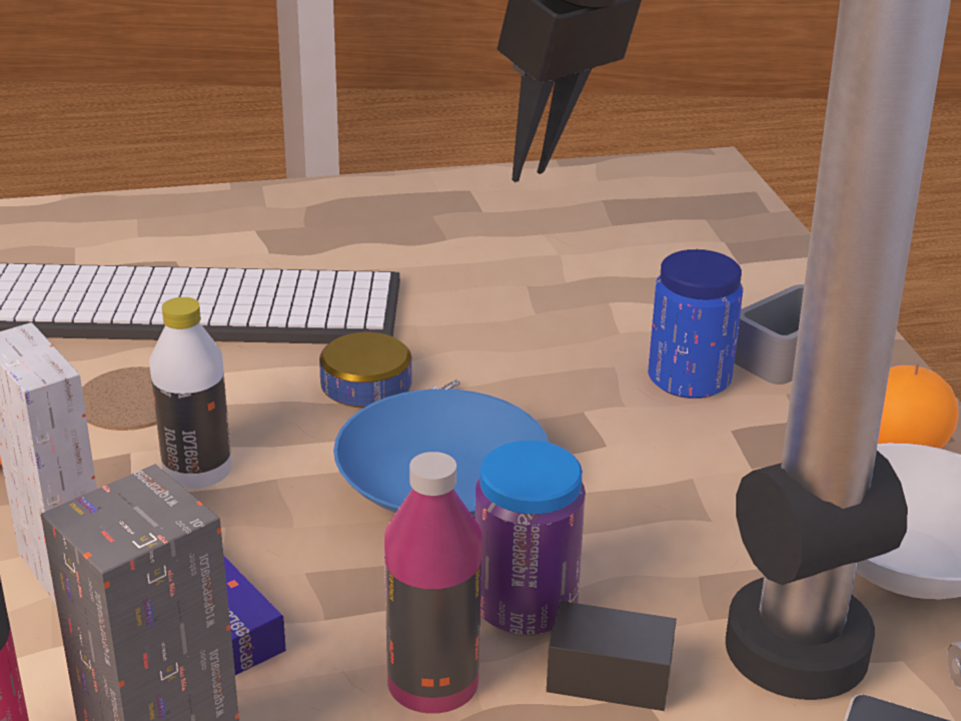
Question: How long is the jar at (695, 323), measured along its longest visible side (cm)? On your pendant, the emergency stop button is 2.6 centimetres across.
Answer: Estimated 13.7 centimeters.

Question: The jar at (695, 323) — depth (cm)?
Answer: The jar at (695, 323) sits about 131.8 centimeters away.

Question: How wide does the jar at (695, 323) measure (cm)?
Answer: I'd say 7.6 centimeters.

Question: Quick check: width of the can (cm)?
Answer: It measures about 8.3 centimeters.

